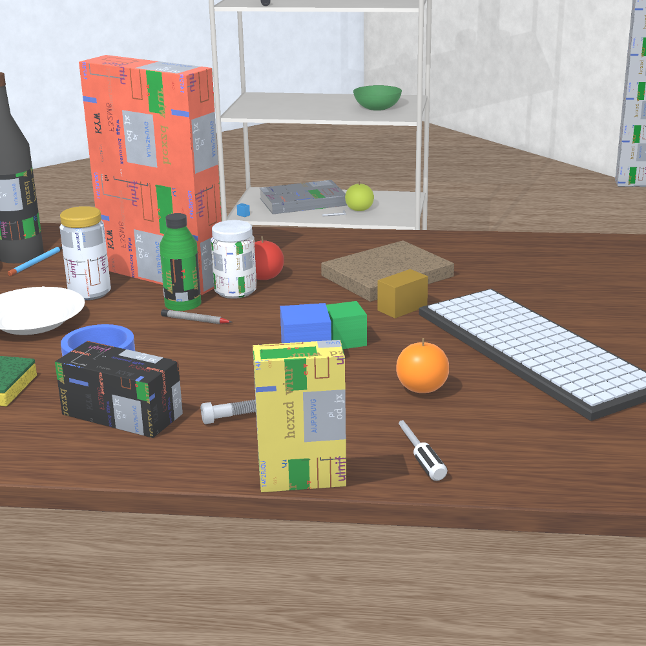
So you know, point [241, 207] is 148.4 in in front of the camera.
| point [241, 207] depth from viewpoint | 148.4 in |
